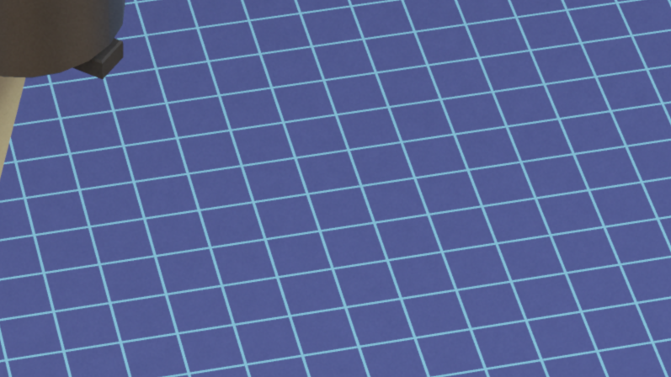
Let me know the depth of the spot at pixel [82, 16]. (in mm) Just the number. 878
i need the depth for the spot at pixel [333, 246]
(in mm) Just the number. 2142
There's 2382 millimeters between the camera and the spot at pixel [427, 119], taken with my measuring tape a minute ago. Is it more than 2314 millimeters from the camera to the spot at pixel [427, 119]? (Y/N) Y.
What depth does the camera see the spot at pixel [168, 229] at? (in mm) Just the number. 2304
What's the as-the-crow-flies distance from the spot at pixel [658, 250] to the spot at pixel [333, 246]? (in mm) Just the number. 200
